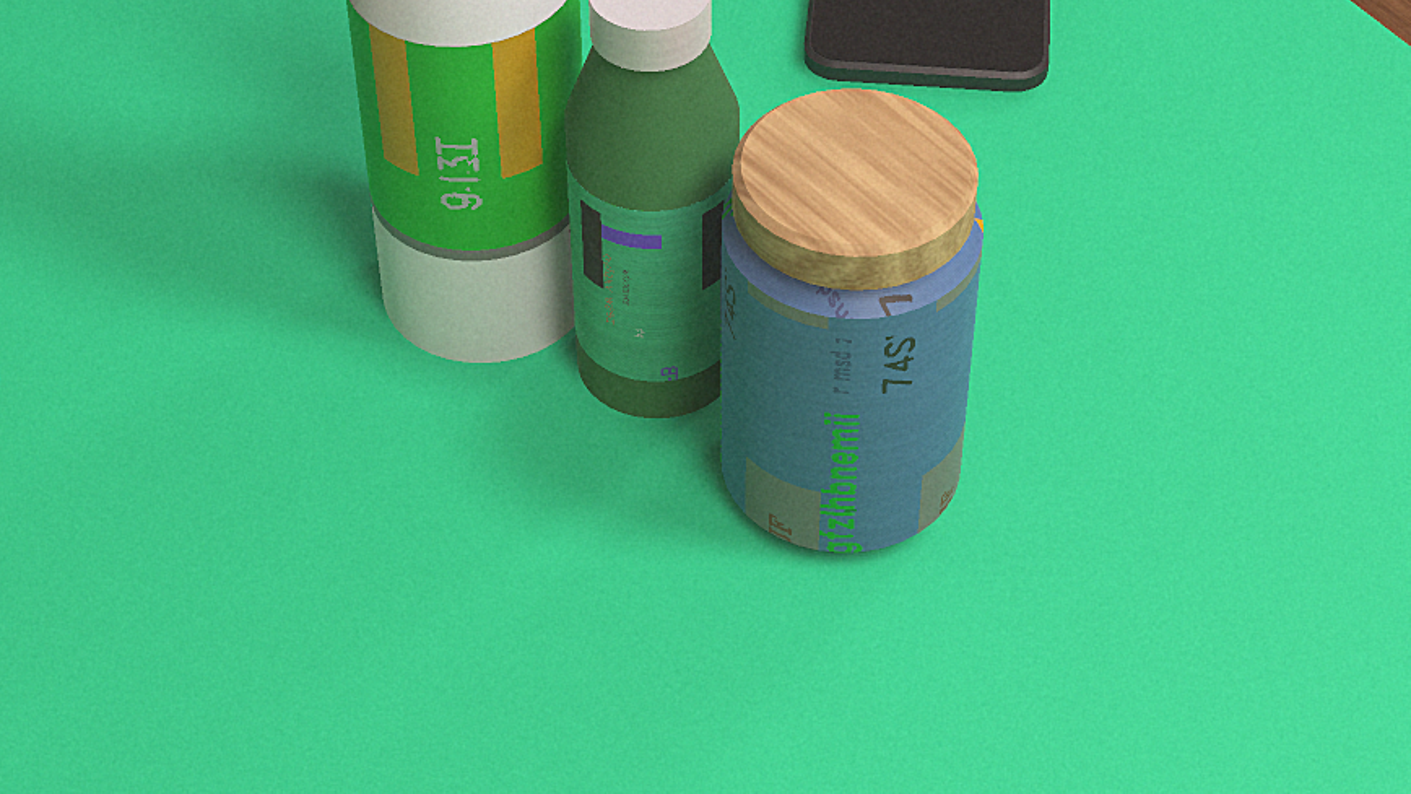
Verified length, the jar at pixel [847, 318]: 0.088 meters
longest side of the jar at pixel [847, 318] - 0.088 meters
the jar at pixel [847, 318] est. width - 0.045 meters
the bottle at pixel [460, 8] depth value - 0.478 meters
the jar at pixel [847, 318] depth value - 0.456 meters
